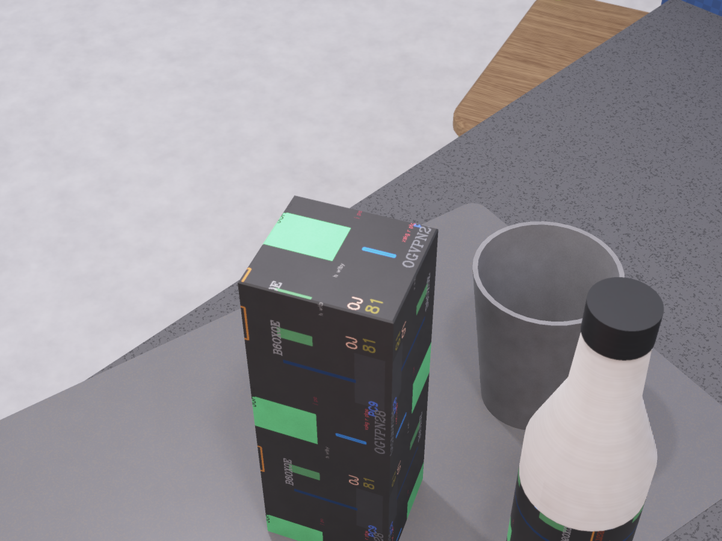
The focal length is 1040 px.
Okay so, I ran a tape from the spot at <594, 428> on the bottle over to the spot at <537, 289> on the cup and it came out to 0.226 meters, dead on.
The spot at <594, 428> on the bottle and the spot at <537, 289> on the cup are 0.226 meters apart.
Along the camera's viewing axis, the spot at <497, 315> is 0.581 meters out.
